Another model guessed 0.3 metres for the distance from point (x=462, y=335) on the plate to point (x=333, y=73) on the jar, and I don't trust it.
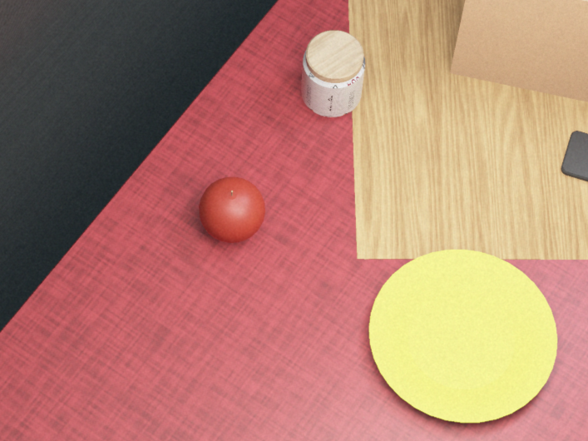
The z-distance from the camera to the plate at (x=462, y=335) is 2.1 metres.
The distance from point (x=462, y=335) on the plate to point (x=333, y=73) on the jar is 0.4 metres.
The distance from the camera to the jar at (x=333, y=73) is 2.1 metres.
